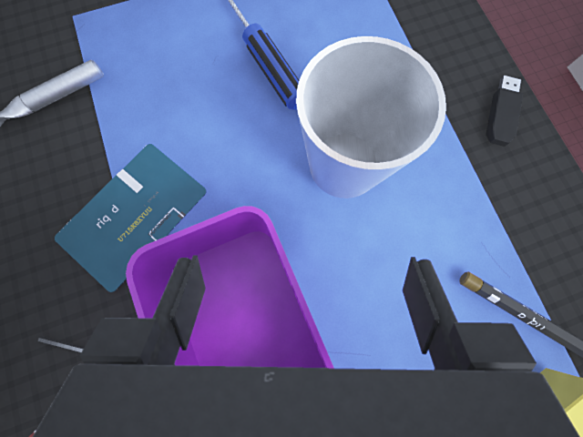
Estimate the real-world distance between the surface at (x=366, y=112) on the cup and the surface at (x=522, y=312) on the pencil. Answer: Around 14.8cm
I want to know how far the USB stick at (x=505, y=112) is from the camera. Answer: Around 22.4cm
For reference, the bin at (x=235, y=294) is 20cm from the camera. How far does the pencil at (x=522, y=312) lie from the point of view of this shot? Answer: Around 19.2cm
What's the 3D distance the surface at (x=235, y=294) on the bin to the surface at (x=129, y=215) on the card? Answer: Around 8.6cm
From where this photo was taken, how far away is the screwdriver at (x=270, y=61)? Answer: Around 22.3cm
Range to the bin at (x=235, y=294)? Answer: 20cm
